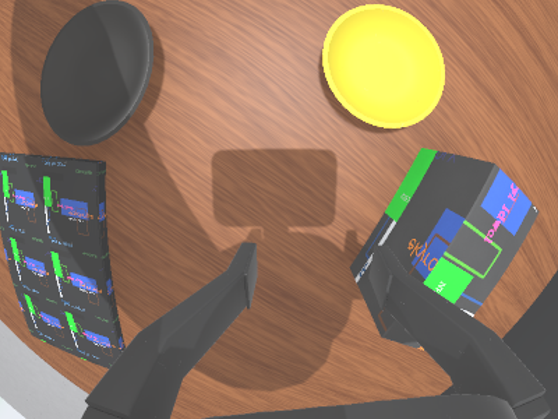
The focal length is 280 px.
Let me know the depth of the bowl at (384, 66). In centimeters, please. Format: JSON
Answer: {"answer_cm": 15.4}
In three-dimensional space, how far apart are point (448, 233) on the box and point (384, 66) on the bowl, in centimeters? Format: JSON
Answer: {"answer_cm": 11.2}
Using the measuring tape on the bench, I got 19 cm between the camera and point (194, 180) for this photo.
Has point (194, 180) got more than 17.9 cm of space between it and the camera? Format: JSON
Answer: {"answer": true}
